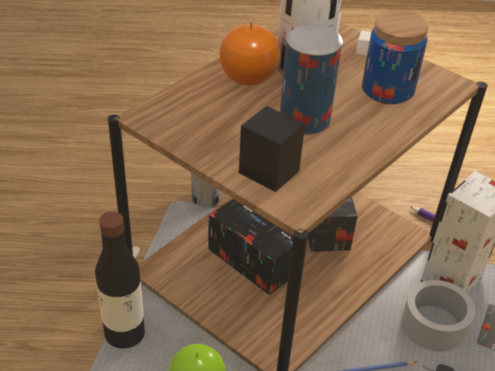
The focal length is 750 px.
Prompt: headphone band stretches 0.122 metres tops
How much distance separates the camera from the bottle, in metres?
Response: 0.995 m, roughly.

